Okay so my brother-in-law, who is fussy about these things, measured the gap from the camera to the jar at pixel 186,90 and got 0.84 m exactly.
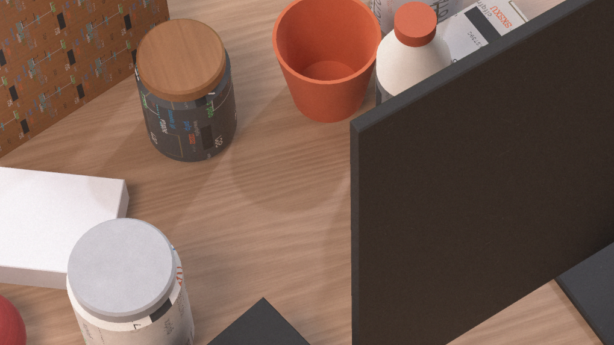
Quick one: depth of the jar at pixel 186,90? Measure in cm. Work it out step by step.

Depth ≈ 84.0 cm (from the question)
So the depth is 84.0 cm.
